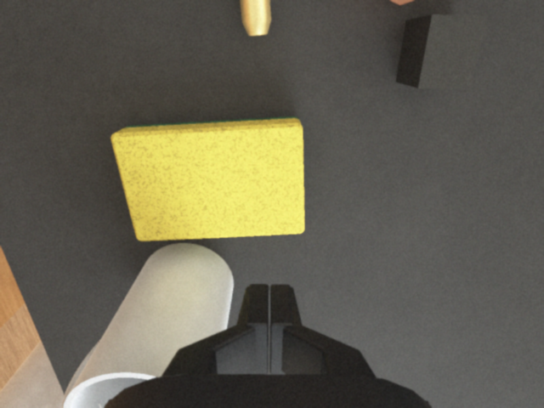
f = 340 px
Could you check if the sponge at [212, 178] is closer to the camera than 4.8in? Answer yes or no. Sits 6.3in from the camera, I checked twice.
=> no
